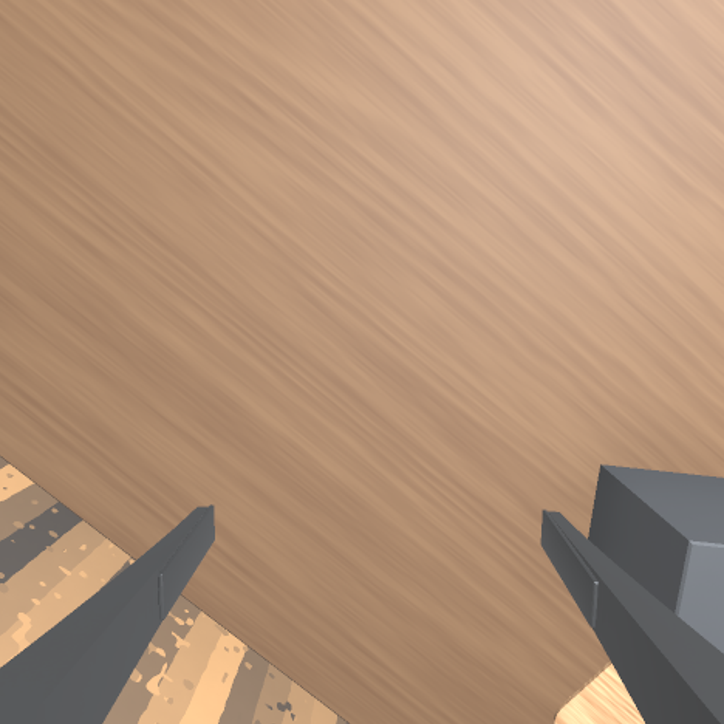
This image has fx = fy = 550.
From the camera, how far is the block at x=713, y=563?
Looks like 182 mm.
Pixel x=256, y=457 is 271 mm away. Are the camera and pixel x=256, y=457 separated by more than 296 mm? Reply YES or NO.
NO
